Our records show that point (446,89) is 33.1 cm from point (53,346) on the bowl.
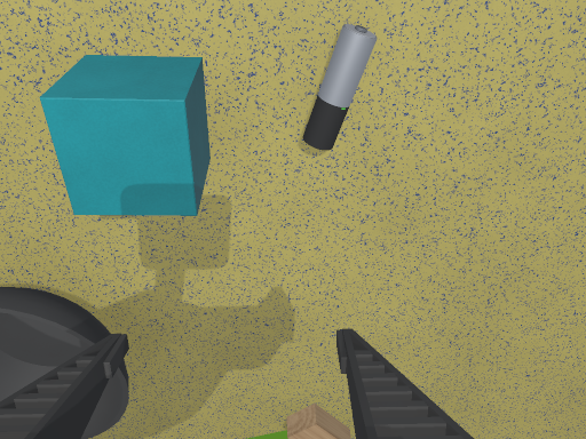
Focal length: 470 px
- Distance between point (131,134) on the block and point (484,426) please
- about 42.8 cm
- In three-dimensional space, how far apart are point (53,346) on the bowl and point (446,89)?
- 33.1 cm
